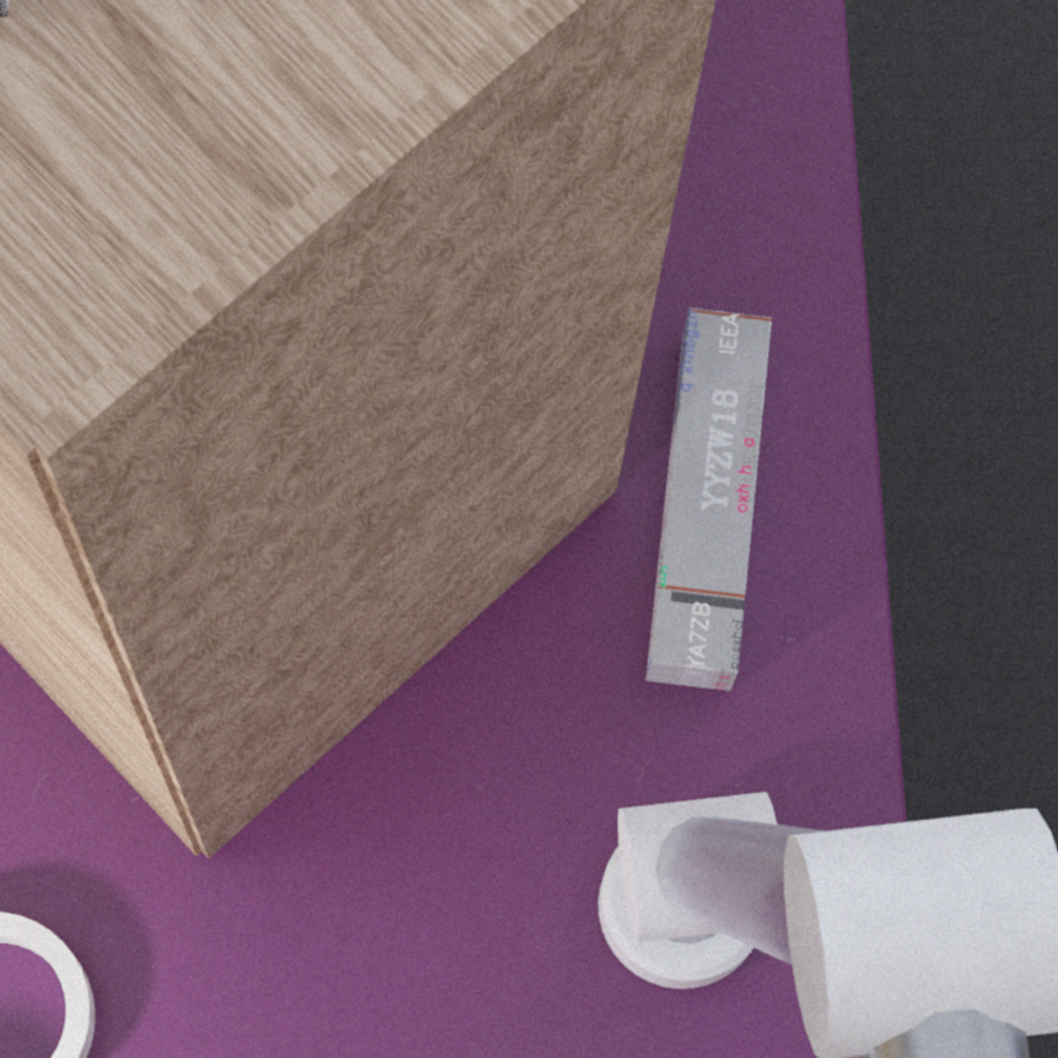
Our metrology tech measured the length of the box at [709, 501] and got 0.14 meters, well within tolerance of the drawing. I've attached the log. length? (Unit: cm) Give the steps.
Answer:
Actual span ≈ 14.0 cm (your figure)
There's nothing to calculate: the length is 14.0 cm.
